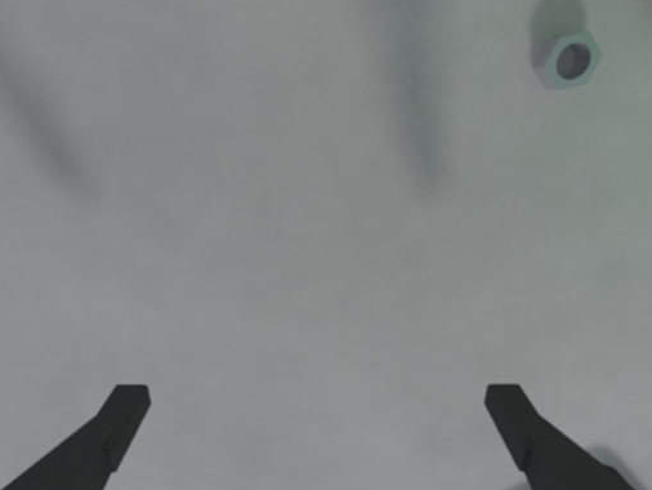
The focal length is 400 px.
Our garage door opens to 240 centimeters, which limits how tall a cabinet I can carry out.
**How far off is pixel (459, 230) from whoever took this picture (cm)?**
13.2

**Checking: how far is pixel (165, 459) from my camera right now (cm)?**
17

